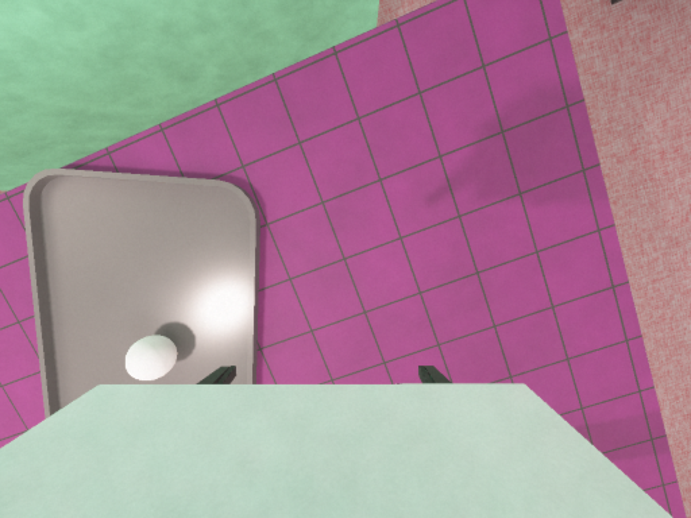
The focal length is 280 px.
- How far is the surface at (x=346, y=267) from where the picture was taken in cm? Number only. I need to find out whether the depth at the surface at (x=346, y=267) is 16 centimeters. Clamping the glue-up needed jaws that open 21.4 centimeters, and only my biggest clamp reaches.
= 28.5
